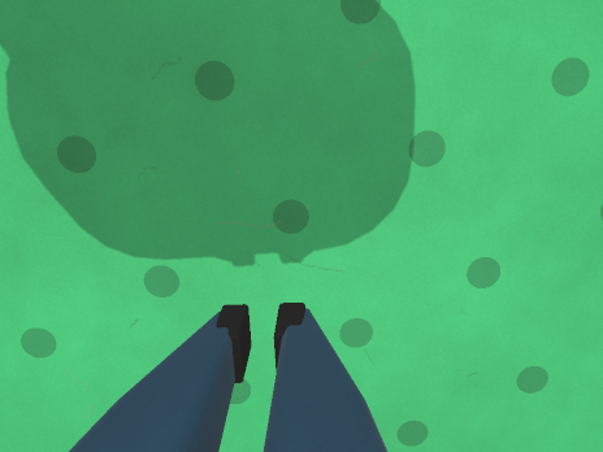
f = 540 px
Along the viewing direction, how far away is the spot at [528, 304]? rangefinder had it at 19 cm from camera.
19 cm
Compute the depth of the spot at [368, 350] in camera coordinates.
about 19.5 cm
